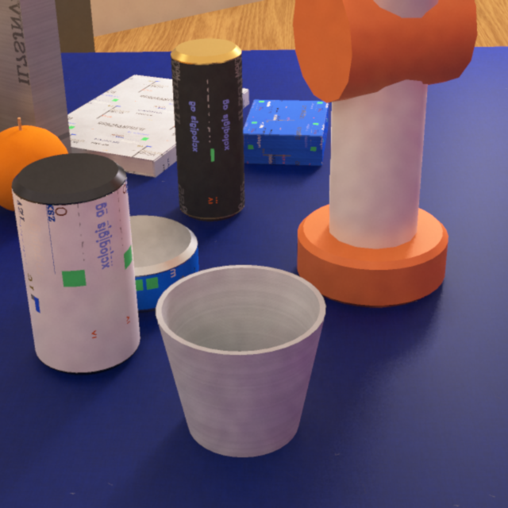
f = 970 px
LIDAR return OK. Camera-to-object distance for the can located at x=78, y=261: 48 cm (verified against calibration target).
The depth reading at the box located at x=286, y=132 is 73.9 cm.
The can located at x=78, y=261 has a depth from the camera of 48 cm.
